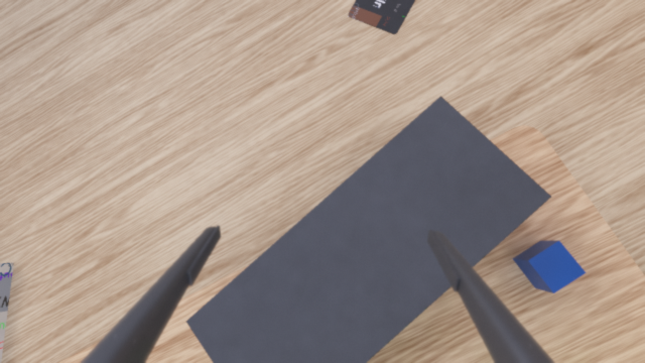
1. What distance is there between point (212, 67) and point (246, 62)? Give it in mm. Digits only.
37
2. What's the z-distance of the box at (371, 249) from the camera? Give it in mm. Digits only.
210
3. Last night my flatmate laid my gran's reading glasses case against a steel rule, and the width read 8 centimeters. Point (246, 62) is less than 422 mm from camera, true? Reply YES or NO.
YES
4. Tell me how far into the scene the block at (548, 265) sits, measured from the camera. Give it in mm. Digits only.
229
